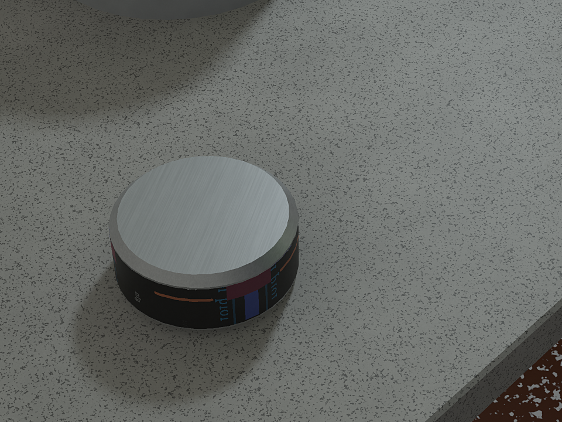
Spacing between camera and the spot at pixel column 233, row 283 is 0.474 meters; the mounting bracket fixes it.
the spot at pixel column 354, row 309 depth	0.498 meters
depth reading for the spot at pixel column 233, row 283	0.474 meters
